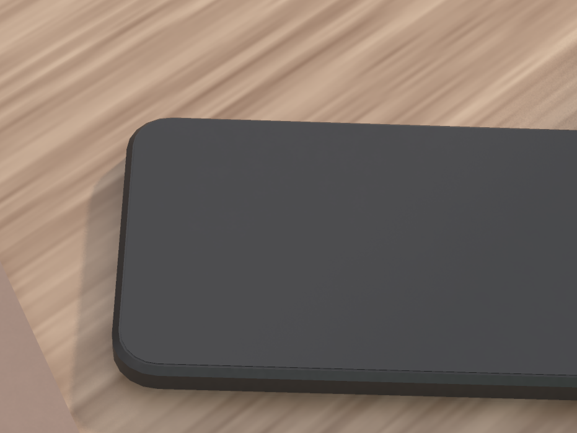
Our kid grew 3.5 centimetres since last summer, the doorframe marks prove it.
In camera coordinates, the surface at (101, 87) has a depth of 44.6 centimetres.
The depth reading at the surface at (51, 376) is 38.8 centimetres.
